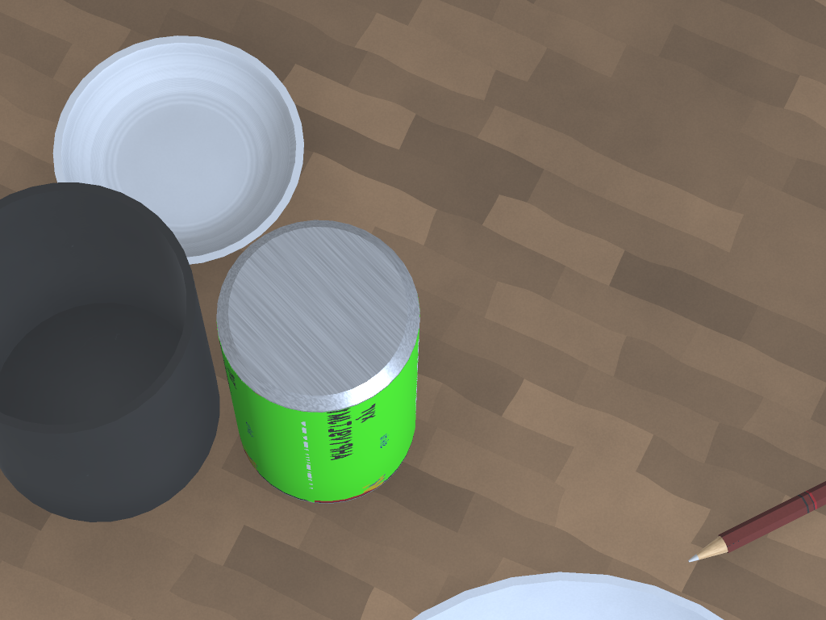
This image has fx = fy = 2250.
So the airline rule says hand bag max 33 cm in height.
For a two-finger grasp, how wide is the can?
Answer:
6 cm.
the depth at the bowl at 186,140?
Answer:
88 cm.
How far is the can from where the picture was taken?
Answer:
72 cm.
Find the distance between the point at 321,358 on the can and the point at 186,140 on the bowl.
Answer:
18 cm.
